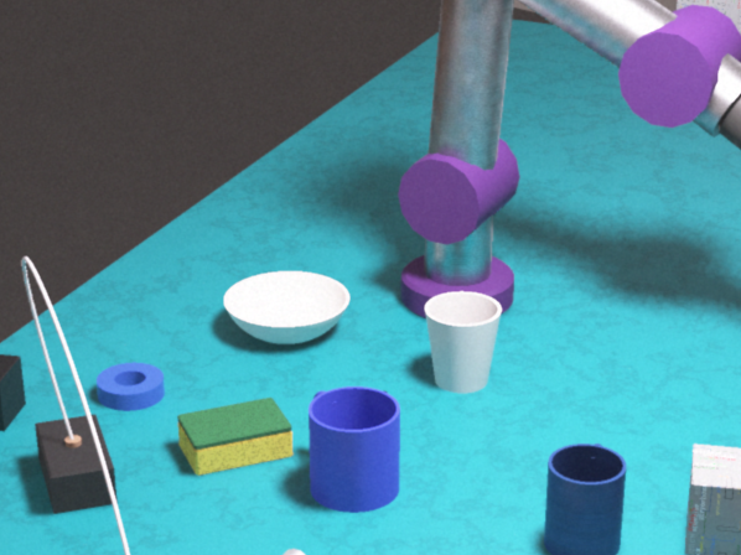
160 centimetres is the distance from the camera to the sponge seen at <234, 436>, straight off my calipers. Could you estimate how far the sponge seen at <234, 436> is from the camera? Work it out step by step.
Distance ≈ 160.0 cm (given)
There's nothing to calculate: the depth is 160.0 cm.
